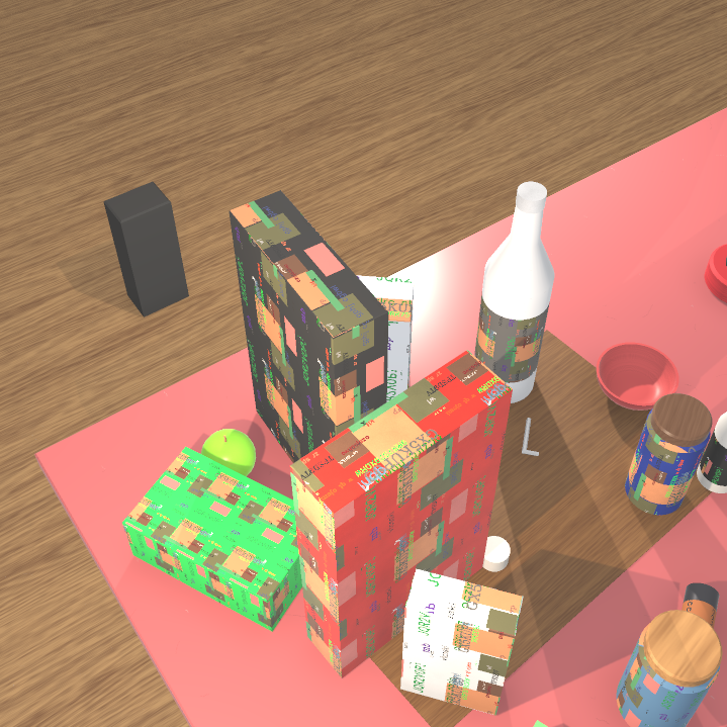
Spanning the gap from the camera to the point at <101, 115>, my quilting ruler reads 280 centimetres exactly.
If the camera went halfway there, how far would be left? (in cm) 140
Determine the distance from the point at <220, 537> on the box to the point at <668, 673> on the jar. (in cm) 41
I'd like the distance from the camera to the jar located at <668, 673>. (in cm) 80
